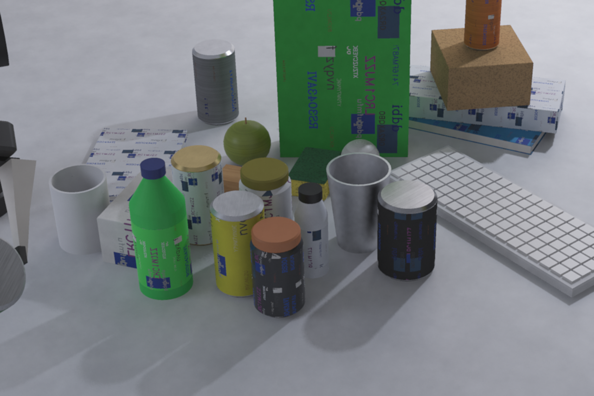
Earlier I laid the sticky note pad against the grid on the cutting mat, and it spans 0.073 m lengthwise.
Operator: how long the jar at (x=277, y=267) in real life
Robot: around 0.12 m
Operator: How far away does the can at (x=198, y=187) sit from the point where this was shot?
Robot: around 1.49 m
